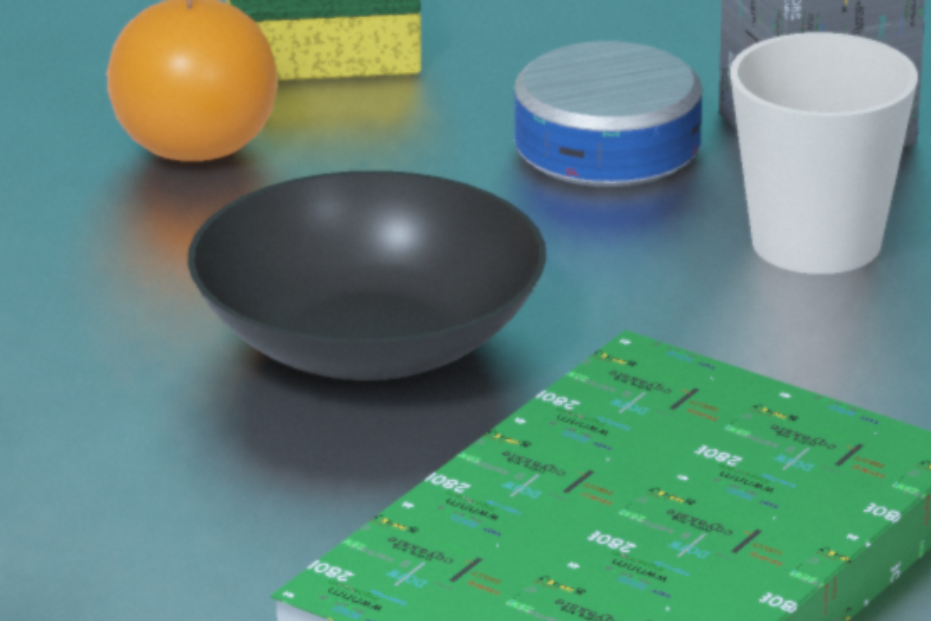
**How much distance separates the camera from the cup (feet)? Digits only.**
6

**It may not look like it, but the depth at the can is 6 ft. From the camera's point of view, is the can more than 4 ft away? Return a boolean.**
true

